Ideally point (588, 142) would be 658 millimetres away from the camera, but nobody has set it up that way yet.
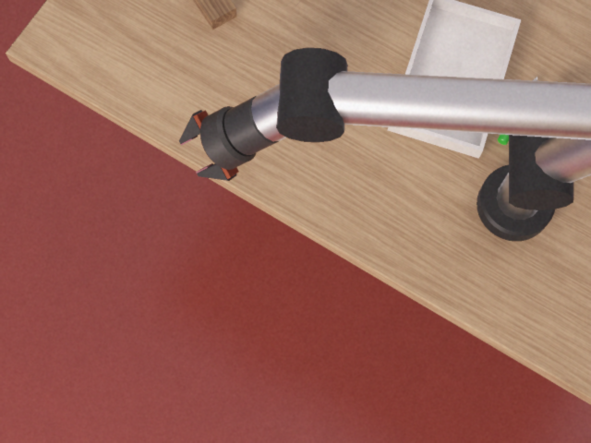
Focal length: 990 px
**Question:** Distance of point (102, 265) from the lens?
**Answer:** Around 2274 millimetres

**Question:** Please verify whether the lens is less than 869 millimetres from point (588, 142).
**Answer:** No

